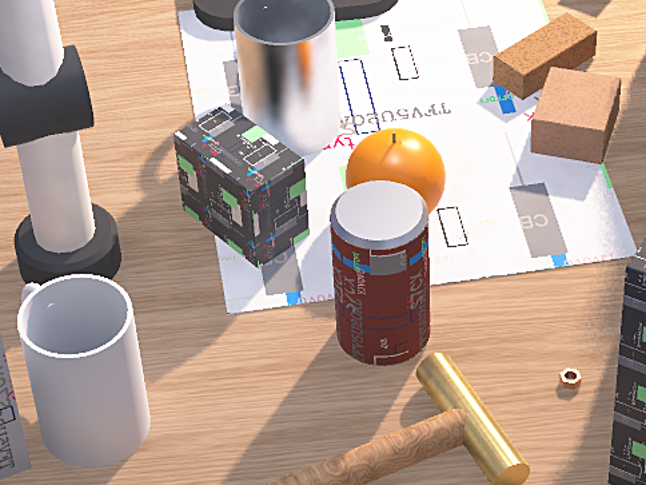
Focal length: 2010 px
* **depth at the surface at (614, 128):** 1.6 metres.
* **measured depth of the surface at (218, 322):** 1.4 metres.
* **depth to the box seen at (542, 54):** 1.6 metres.
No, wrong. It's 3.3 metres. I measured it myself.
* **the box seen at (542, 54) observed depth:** 3.3 metres.
